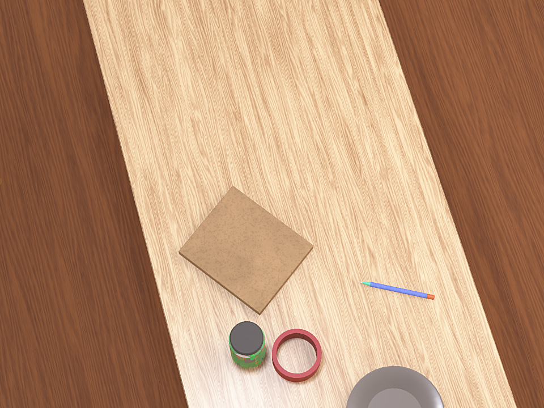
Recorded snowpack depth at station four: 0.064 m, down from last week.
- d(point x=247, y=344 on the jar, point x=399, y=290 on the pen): 0.34 m.
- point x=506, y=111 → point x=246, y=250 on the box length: 1.36 m.
